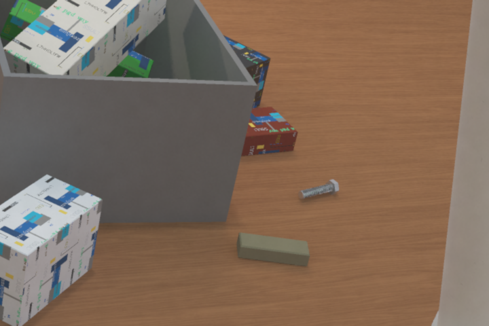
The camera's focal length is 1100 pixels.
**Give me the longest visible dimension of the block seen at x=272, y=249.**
3.1 inches

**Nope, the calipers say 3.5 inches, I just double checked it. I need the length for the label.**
3.5 inches

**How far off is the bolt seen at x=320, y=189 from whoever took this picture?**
58.6 inches

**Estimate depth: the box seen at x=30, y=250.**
43.5 inches

